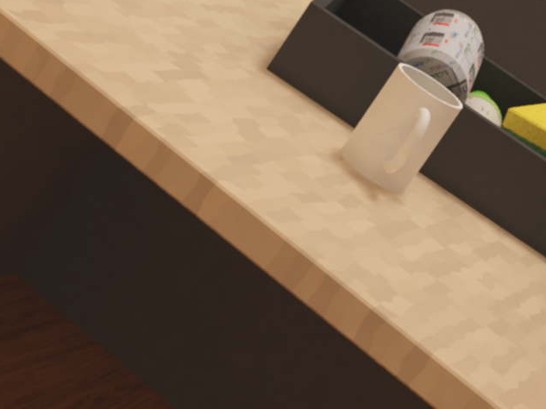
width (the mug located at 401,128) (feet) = 0.2
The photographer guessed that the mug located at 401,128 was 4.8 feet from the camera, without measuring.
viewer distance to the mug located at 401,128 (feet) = 4.7
